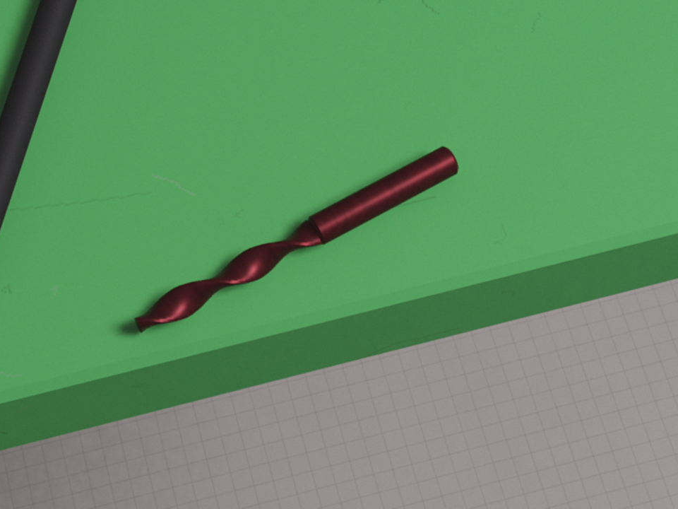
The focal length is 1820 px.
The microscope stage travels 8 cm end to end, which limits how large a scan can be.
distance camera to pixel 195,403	122 cm.
